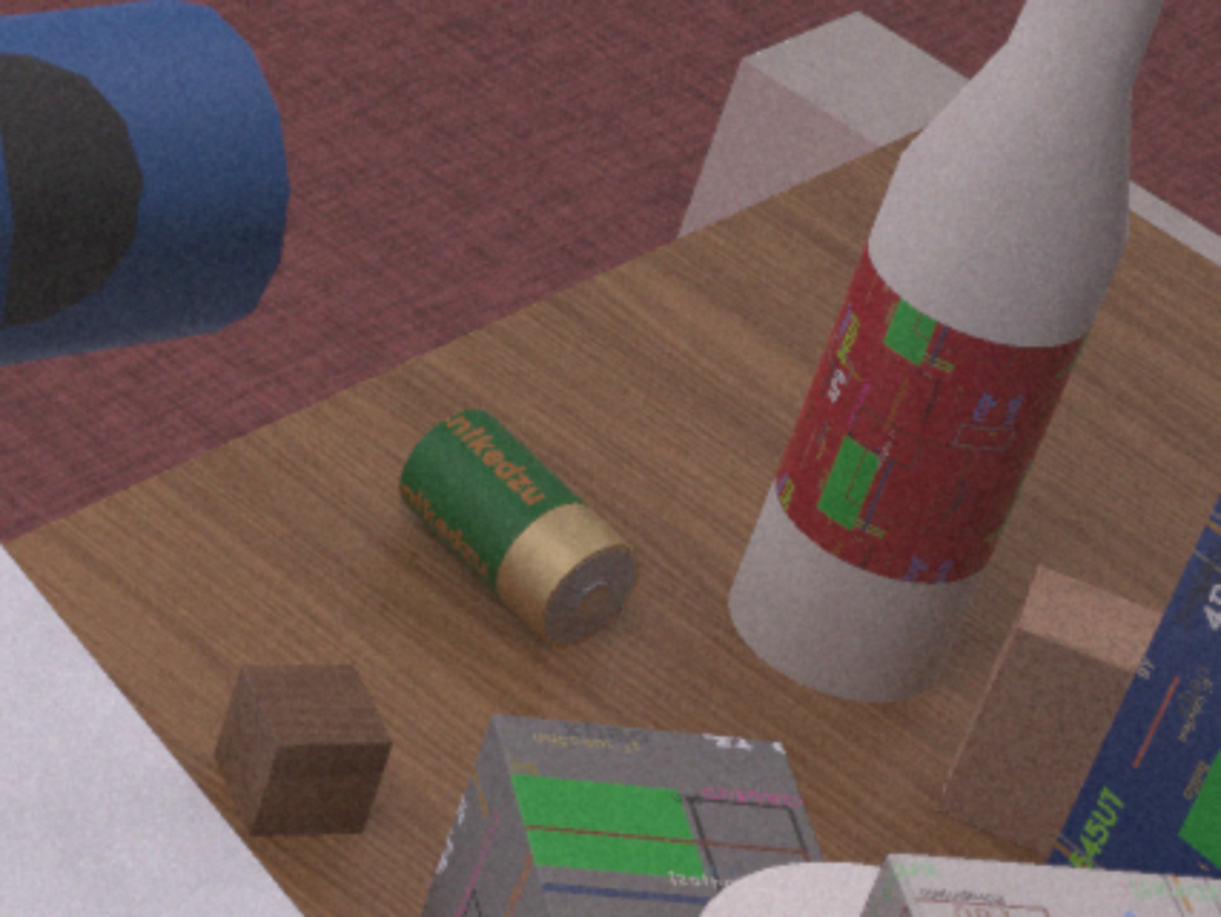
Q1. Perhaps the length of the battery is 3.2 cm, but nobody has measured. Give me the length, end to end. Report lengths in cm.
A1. 6.8 cm

